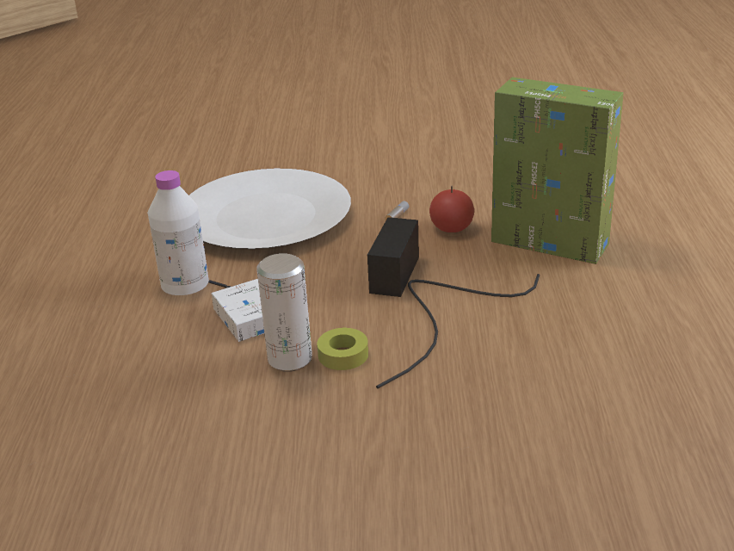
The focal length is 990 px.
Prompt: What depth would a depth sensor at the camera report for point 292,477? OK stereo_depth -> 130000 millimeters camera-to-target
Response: 130000 millimeters can't be right. It looks like about 1004 millimeters.

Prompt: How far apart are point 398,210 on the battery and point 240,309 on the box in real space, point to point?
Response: 342 millimeters

